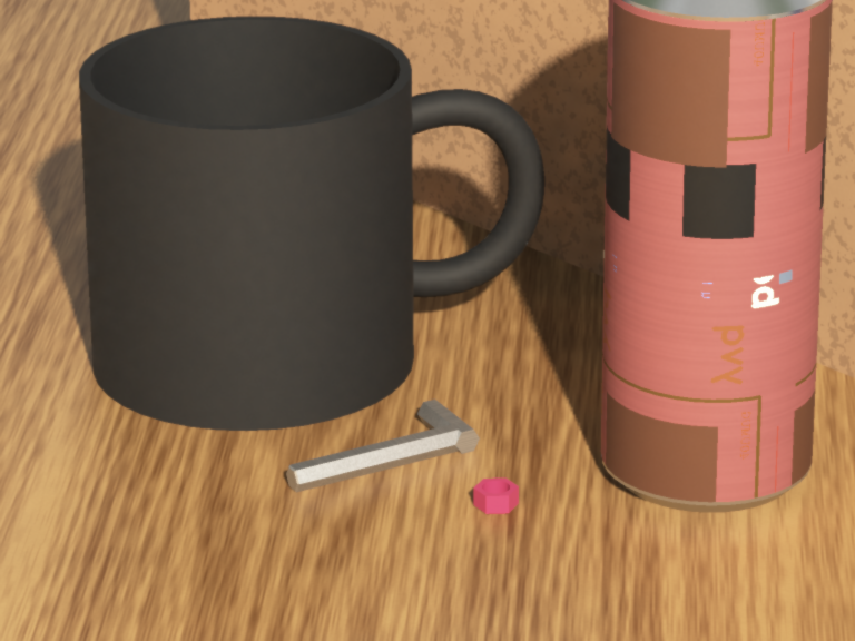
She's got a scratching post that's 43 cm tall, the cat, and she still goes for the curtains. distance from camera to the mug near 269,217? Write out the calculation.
Real size ≈ 12.2 cm
Edges: (86, 231), (542, 209)
Size in pixels = √((542 − 86)² + (231 − 209)²) = 457 px
Focal length ≈ 3330 px
Distance from the camera = focal length × real size ÷ size in pixels = 3330 × 12.2 ÷ 457 = 88.9 cm
